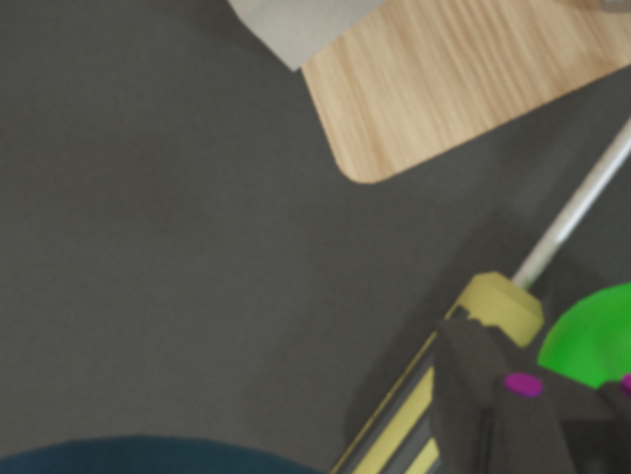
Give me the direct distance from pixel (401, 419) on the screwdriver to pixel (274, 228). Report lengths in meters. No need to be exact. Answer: About 0.06 m.
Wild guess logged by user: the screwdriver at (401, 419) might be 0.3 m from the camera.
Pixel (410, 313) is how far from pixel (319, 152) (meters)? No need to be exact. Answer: About 0.05 m.
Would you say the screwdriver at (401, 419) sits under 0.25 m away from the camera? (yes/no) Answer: Yes.
